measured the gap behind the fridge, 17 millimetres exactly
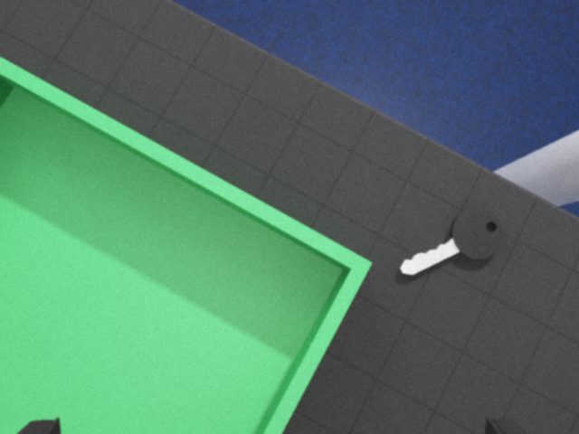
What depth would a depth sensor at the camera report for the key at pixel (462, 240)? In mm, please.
184 millimetres
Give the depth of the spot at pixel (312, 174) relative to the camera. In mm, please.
189 millimetres
